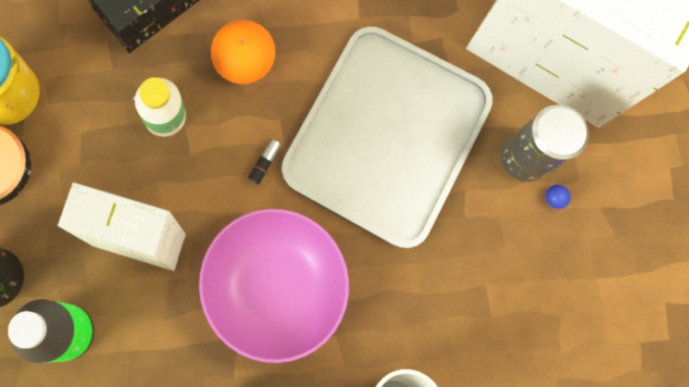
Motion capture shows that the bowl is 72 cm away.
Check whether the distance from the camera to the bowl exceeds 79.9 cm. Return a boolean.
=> false
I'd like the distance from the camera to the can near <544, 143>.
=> roughly 64.9 cm
